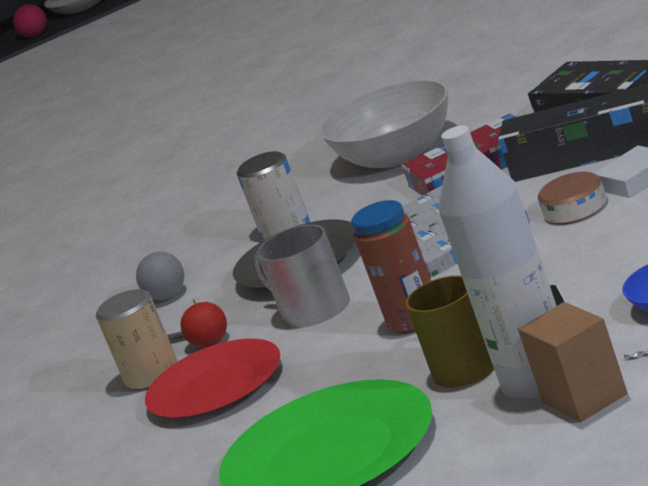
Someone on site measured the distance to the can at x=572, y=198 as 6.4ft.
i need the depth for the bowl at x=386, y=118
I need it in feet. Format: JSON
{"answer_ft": 7.5}

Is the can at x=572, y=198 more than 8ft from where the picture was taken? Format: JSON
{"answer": false}

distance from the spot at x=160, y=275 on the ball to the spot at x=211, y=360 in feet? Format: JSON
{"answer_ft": 0.6}

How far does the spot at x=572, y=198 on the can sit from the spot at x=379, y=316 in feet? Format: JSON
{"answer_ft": 0.7}

